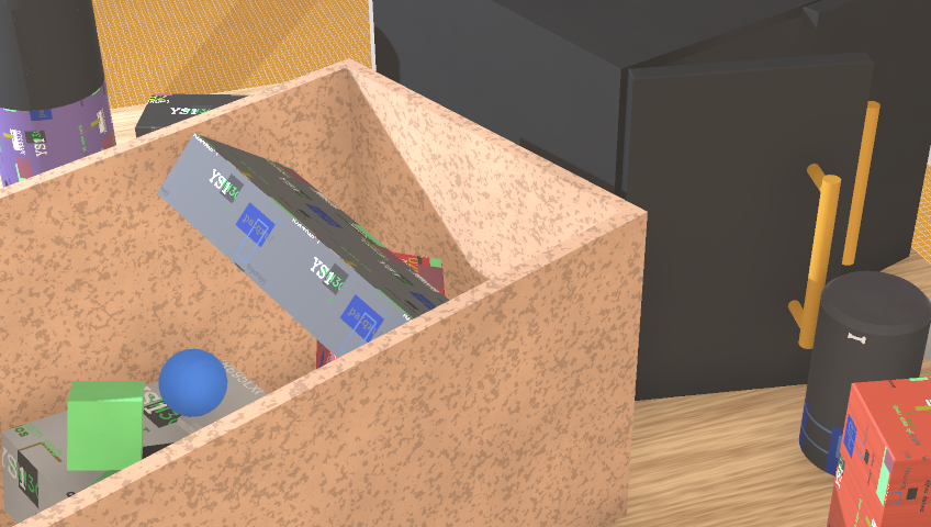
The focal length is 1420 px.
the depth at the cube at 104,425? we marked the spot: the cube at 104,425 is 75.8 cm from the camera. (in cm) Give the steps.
Depth ≈ 75.8 cm (your figure)
There's nothing to calculate: the depth is 75.8 cm.
